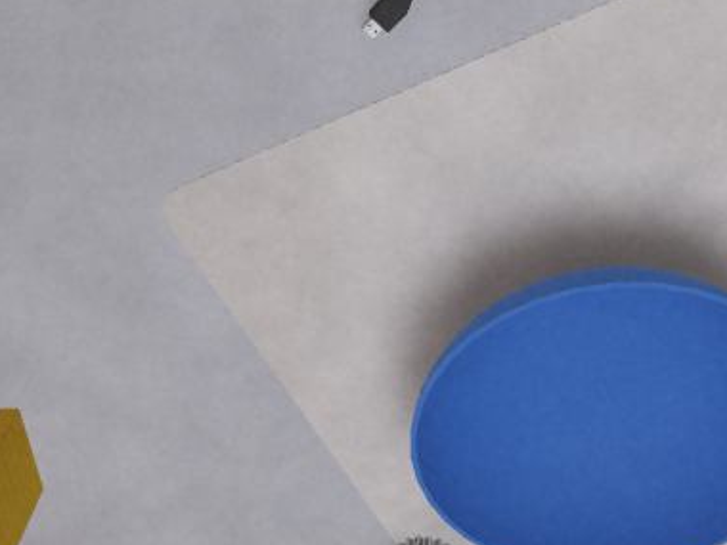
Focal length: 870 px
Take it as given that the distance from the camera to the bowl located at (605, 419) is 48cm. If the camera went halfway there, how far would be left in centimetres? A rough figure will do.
Going by the figure you gave, it's 24cm.
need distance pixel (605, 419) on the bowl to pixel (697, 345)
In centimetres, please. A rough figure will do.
7cm
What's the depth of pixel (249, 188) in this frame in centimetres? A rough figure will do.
It's 42cm away.
